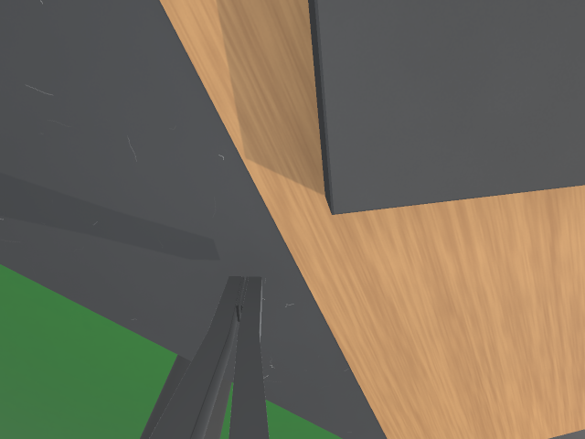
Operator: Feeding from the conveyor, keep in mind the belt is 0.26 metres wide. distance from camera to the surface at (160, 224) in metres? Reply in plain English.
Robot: I'd say 0.14 metres.
